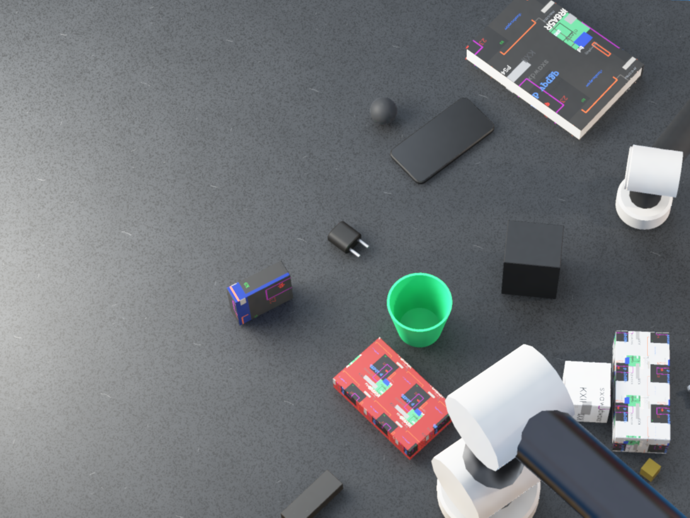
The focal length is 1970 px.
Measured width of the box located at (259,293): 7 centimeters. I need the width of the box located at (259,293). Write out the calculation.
Physical span ~ 7.0 cm (as stated)
There's nothing to calculate: the width is 7.0 cm.
